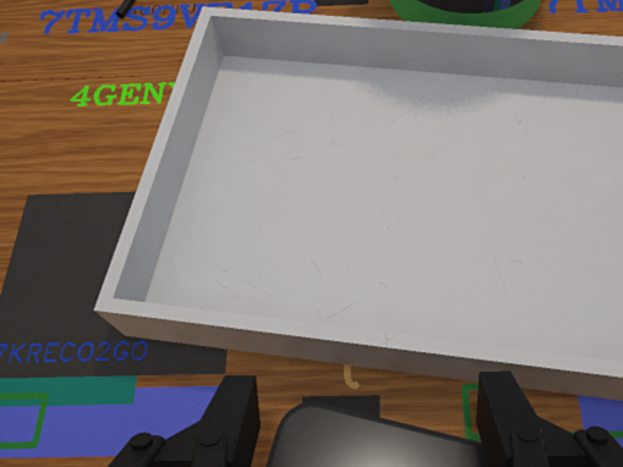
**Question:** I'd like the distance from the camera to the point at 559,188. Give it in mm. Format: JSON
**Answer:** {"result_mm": 210}

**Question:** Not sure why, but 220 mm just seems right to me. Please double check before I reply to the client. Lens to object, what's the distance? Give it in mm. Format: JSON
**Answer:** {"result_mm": 210}

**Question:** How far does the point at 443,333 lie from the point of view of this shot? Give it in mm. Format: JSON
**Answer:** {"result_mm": 191}

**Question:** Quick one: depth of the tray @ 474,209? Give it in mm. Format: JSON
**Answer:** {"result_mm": 210}

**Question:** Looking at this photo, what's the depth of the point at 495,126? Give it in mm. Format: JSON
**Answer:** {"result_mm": 226}

